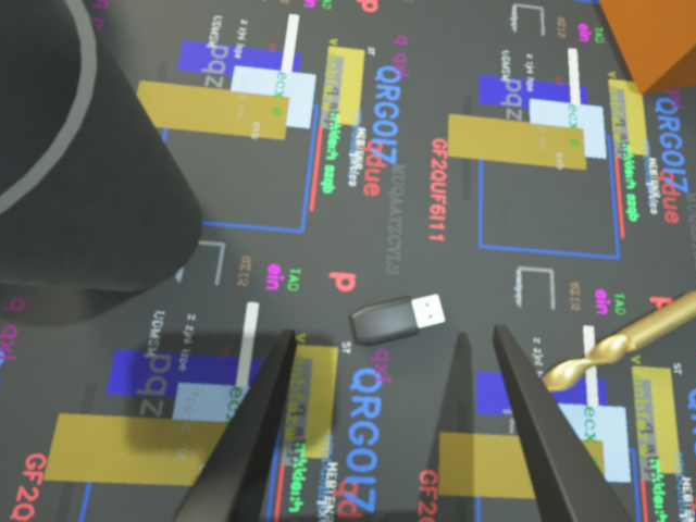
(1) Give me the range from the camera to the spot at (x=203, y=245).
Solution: I'd estimate 18.8 cm.
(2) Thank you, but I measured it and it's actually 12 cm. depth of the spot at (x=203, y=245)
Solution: Depth: 12 cm.
